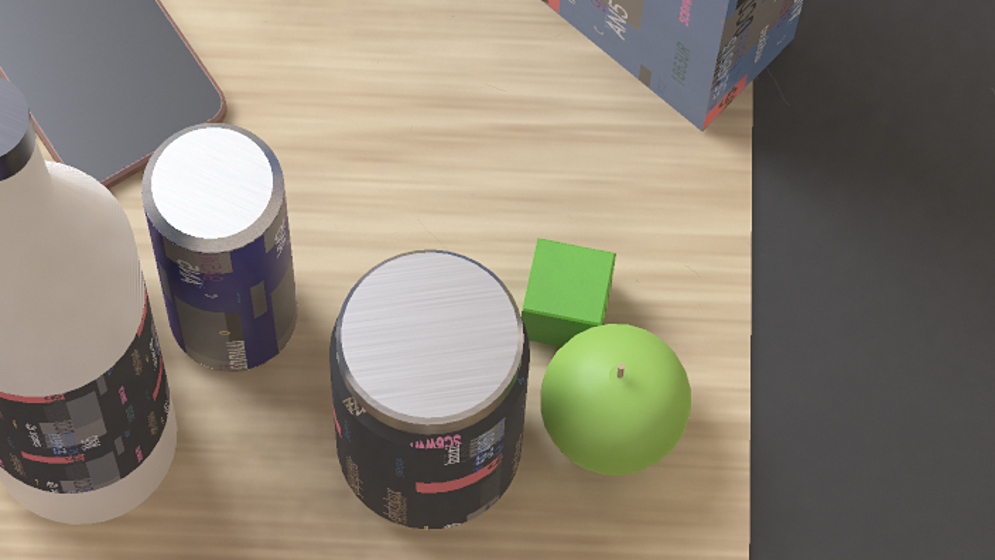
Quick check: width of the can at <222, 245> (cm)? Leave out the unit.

5.1

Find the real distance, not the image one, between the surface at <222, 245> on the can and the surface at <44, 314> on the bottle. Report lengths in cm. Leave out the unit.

10.7

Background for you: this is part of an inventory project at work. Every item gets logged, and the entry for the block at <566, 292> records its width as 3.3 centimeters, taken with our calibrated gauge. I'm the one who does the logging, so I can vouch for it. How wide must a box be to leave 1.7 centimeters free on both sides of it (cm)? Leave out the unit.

6.7

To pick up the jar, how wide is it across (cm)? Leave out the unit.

7.3

